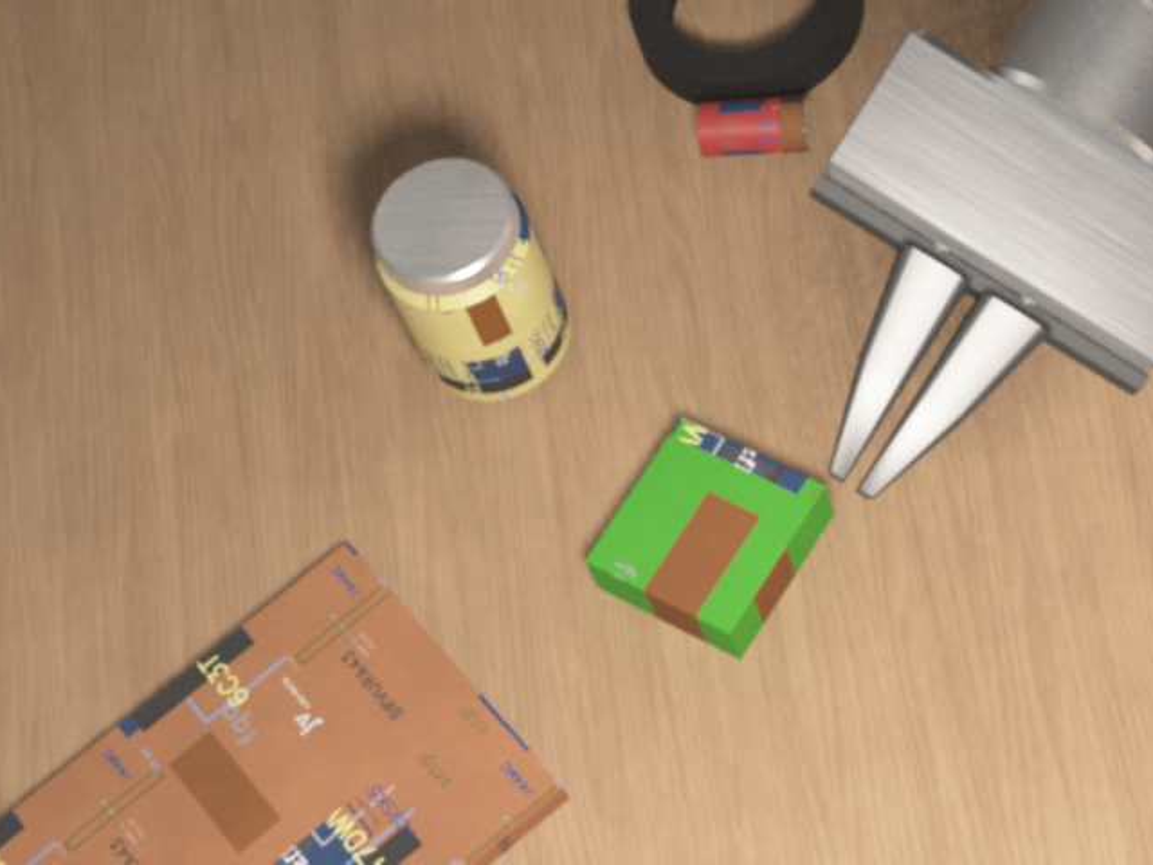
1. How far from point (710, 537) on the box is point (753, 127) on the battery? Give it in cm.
21 centimeters
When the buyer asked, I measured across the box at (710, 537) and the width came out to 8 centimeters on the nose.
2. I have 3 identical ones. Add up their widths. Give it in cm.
24 centimeters
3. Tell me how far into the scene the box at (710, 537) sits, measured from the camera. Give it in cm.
140 centimeters
